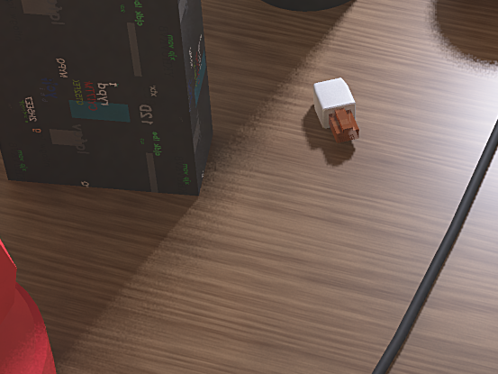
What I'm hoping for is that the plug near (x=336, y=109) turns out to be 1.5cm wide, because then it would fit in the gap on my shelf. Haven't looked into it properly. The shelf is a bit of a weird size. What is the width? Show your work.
Distance ≈ 71.9 cm
Opposite edges: (317, 115), (355, 107)
Span in pixels = √((355 − 317)² + (115 − 107)²) = 39 px
Focal length ≈ 1430 px
True span = distance × span in pixels ÷ focal length = 71.9 × 39 ÷ 1430 = 2.0 cm
